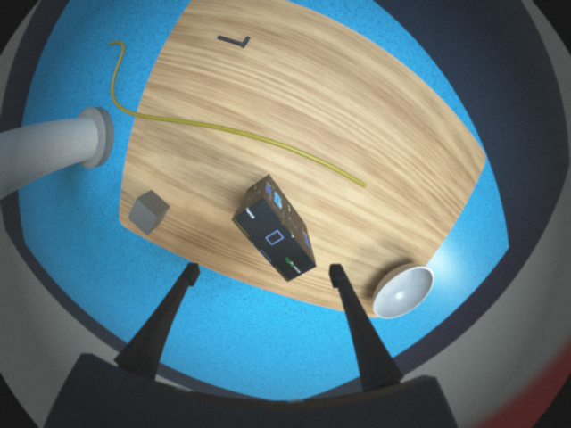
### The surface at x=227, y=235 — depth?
10 inches

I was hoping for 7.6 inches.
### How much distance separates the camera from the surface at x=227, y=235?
10 inches

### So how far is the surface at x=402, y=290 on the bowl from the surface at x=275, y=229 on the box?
11.5 inches

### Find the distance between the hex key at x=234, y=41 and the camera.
6.2 inches

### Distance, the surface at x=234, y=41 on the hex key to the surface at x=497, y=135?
86.3 inches

